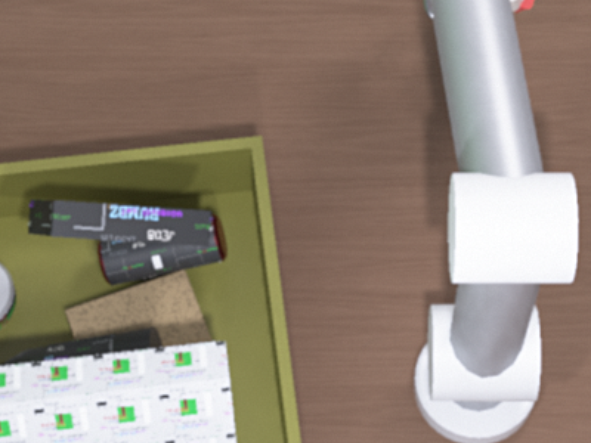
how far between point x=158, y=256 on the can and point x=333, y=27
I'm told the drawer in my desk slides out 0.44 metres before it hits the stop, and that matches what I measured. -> roughly 0.37 metres
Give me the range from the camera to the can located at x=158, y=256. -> roughly 2.66 metres
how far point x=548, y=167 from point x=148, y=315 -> roughly 0.49 metres
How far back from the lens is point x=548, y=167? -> roughly 2.78 metres
